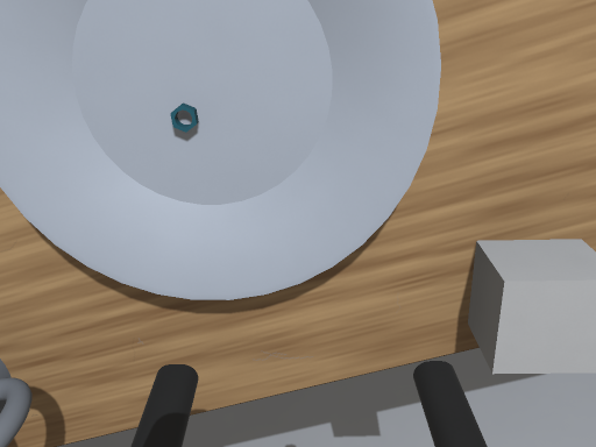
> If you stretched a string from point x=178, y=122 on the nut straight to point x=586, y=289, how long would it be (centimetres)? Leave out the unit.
17.2
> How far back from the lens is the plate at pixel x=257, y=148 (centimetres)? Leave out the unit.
23
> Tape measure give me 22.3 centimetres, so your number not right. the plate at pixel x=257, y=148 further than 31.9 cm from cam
No
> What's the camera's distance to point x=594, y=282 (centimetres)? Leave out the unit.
20.6
